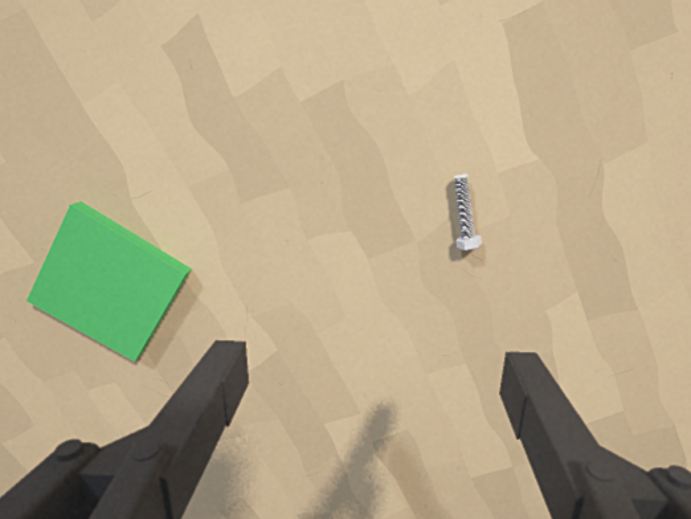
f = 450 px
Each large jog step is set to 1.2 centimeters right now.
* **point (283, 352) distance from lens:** 22.6 centimeters
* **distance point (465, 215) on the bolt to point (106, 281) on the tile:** 16.3 centimeters
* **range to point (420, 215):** 19.7 centimeters
